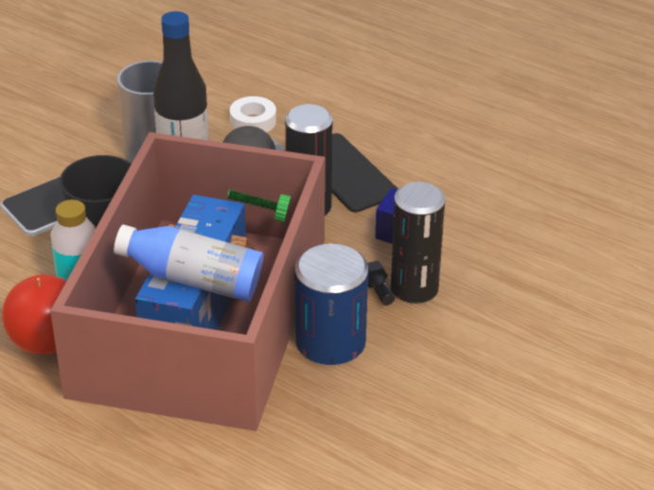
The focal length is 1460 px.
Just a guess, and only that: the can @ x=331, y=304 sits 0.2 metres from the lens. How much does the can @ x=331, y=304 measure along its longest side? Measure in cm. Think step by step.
Depth ≈ 150.1 cm
Endpoints: (331, 244), (331, 365)
Size in pixels = 365 - 244 = 121 px
Actual size = depth × size in pixels / focal length = 150.1 × 121 / 1460 = 12.4 cm
